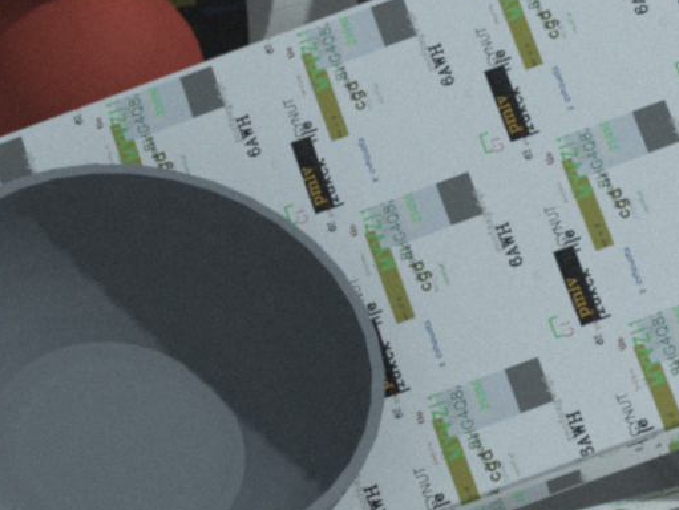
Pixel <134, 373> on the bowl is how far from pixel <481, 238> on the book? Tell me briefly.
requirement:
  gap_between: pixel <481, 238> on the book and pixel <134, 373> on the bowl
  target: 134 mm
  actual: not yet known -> Somewhere around 90 mm.
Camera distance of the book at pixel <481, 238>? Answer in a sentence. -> It's 749 mm away.
